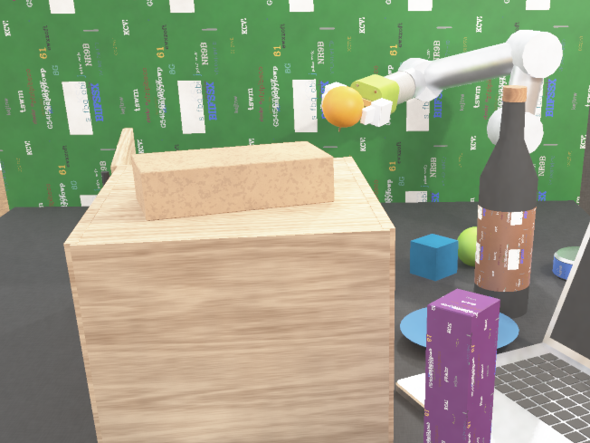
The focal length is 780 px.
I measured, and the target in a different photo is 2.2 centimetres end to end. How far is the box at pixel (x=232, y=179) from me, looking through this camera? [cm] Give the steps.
True size ≈ 17.9 cm
Opposite edges: (135, 188), (333, 172)
Size in pixels = sqrt((333 - 135)^2 + (188 - 172)^2) = 199 px
Distance from the camera = focal length * true size / size in pixels = 780 * 17.9 / 199 = 70.2 cm
